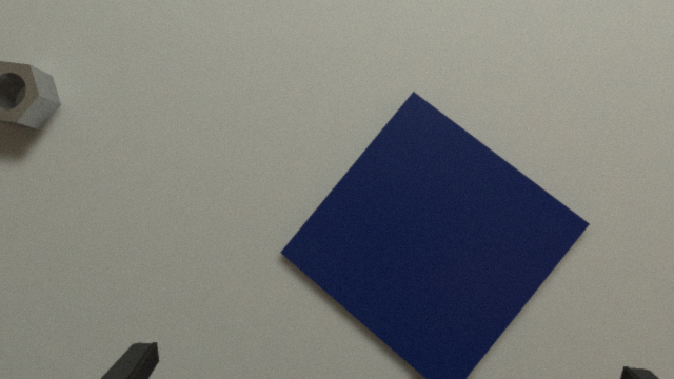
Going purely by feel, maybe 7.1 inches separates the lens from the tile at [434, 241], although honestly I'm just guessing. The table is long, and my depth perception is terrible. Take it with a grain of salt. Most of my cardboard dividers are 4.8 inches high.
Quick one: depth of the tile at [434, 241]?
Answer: 5.2 inches
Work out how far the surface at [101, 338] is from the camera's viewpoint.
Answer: 5.5 inches
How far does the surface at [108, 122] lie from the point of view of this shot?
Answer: 5.9 inches
